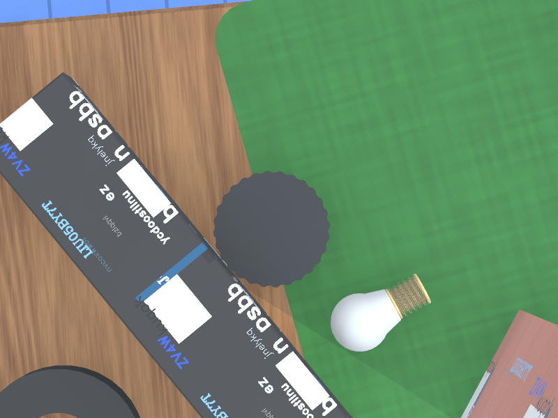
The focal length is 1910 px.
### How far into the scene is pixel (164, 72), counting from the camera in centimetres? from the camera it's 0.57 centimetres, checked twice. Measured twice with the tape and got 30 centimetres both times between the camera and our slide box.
About 77.4 centimetres, going by the photo. Is 0.57 centimetres a typo?

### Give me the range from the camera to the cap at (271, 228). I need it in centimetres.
75.5 centimetres

